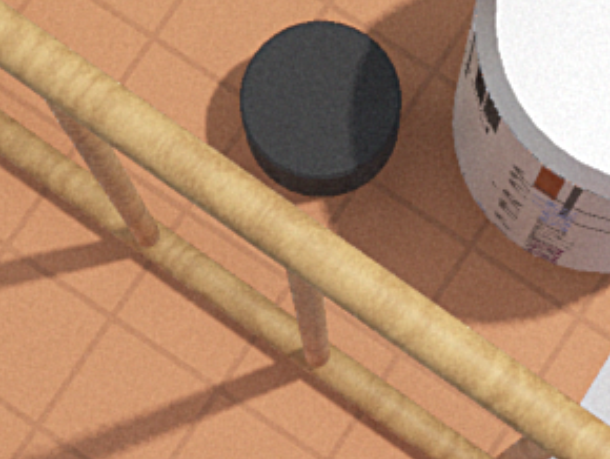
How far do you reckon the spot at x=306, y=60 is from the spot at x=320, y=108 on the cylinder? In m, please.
0.012 metres.
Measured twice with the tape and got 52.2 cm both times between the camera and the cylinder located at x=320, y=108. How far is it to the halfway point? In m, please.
0.261 metres.
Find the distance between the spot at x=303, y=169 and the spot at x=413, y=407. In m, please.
0.063 metres.
